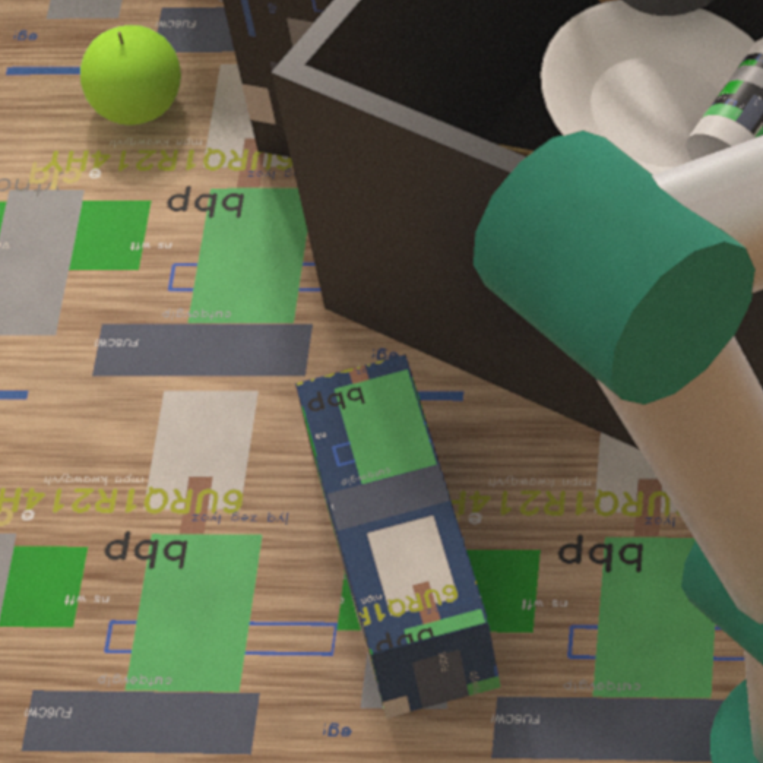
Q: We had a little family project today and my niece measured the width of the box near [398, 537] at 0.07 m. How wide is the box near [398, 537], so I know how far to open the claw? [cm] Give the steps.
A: True size = 7.0 cm (your figure)
No estimate is needed, so the answer is 7.0 cm.
